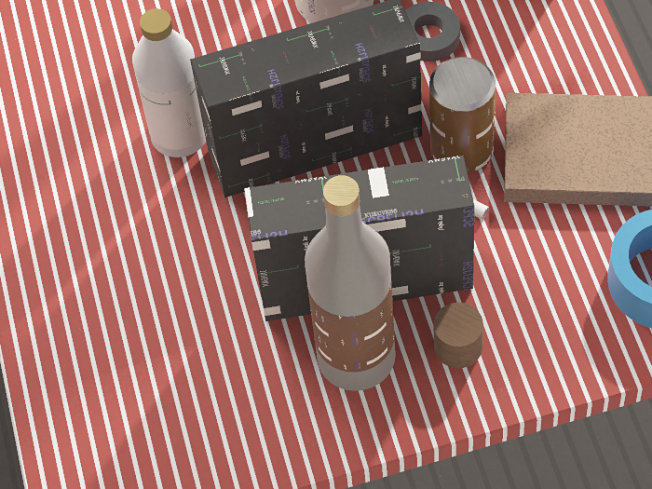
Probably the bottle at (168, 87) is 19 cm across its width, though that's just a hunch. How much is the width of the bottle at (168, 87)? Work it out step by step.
Distance from the camera ≈ 181.8 cm
Edges: (139, 89), (193, 77)
Size in the image = √((193 − 139)² + (89 − 77)²) = 55 px
Focal length ≈ 1830 px
Physical size = distance from the camera × size in the image ÷ focal length = 181.8 × 55 ÷ 1830 = 5.5 cm
